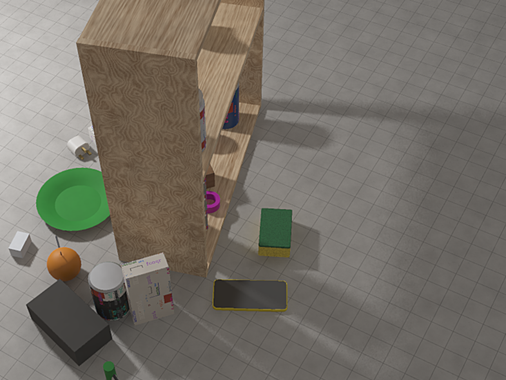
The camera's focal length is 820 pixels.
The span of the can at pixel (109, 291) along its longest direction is 0.12 meters.
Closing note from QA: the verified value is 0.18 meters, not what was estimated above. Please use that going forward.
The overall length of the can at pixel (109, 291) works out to 0.18 meters.
